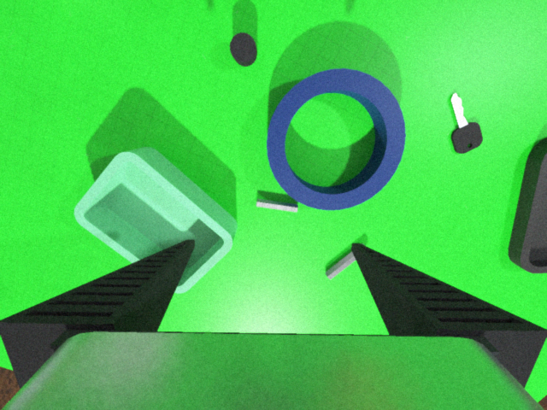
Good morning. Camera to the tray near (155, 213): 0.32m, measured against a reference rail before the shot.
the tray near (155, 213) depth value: 0.32m
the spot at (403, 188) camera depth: 0.32m
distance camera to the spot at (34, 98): 0.28m
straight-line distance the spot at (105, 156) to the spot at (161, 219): 0.09m
